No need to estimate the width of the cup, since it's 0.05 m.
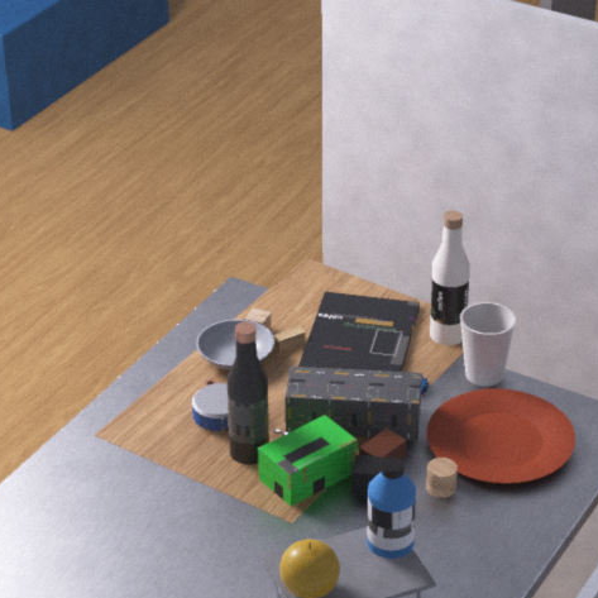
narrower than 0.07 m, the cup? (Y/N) Y
